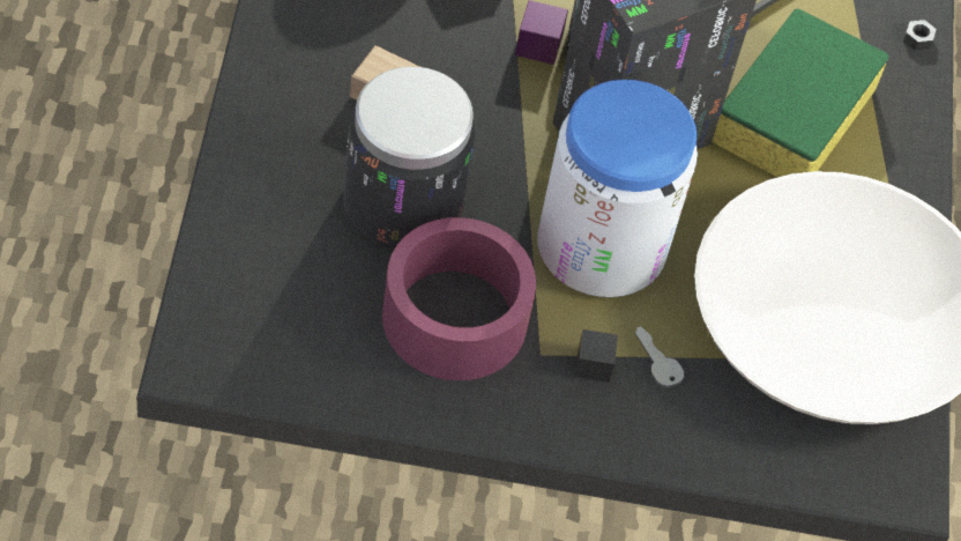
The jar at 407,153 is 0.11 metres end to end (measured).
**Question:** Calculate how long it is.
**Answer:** 0.11 metres

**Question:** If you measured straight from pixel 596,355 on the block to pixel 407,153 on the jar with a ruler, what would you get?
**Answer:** About 0.16 metres

